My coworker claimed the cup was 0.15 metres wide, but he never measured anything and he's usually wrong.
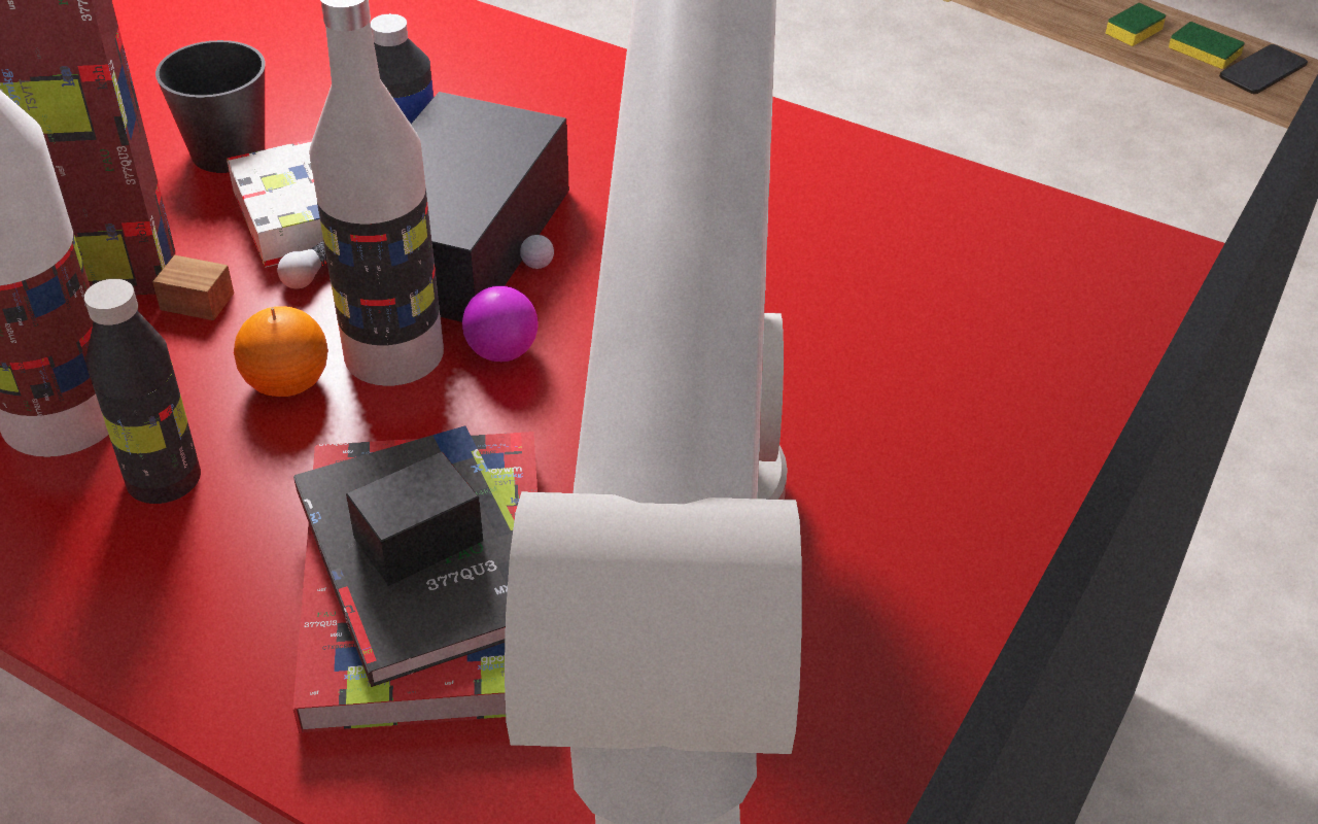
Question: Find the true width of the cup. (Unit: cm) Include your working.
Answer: Distance ≈ 132.2 cm
Opposite edges: (176, 122), (265, 83)
Apparent size = sqrt((265 - 176)^2 + (122 - 83)^2) = 97 px
Focal length ≈ 1560 px
Physical size = distance * apparent size / focal length = 132.2 * 97 / 1560 = 8.2 cm
